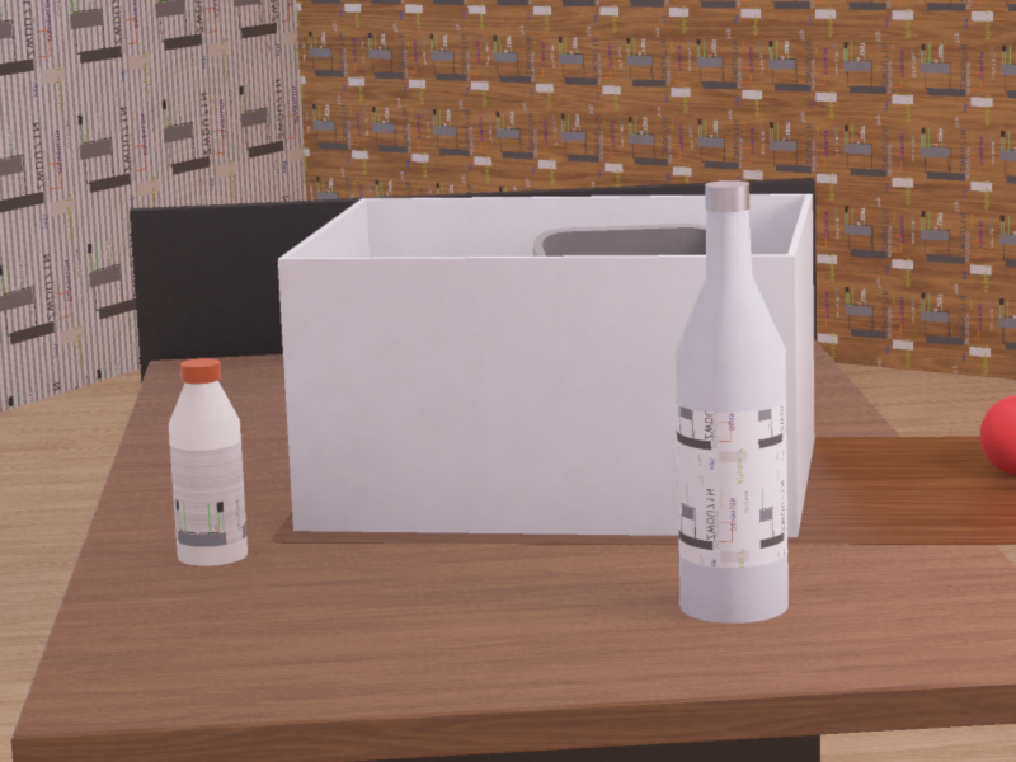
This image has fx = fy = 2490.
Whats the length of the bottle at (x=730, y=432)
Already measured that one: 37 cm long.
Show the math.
Physical size ~ 37.0 cm (given)
No estimate is needed, so the answer is 37.0 cm.
